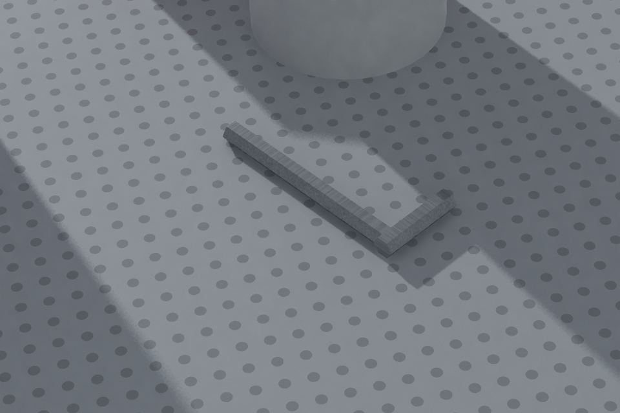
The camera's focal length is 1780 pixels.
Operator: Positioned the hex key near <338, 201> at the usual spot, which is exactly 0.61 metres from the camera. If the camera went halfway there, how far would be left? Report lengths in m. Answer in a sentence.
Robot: Going by the figure you gave, it's 0.305 metres.
